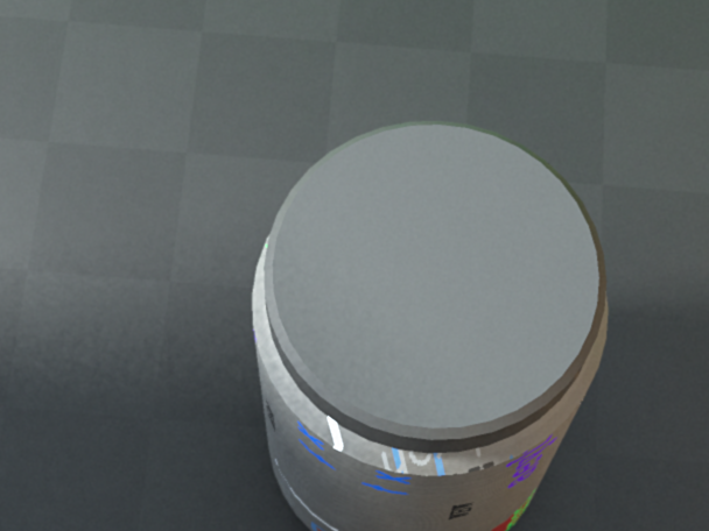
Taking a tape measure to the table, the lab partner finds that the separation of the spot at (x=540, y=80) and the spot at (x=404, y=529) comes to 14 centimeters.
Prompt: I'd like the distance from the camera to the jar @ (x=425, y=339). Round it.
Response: The camera is 27 centimeters from the jar @ (x=425, y=339).

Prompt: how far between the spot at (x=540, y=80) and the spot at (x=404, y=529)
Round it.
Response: It comes to 14 centimeters.

